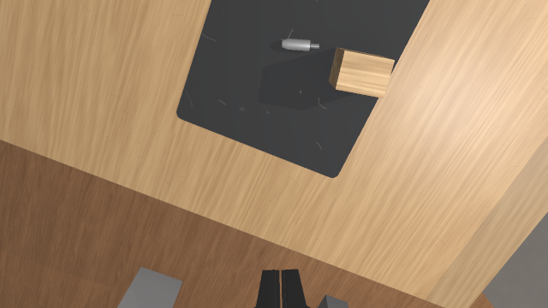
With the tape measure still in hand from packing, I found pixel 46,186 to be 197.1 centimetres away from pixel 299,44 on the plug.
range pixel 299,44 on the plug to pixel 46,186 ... 197.1 centimetres
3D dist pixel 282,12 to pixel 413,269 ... 54.2 centimetres
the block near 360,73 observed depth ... 47.5 centimetres
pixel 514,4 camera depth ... 51.1 centimetres
